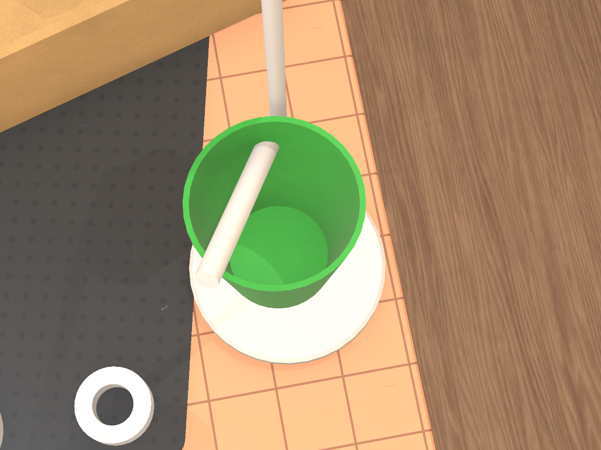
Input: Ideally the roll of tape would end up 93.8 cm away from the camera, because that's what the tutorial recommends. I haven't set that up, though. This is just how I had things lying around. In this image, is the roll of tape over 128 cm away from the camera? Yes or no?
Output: no
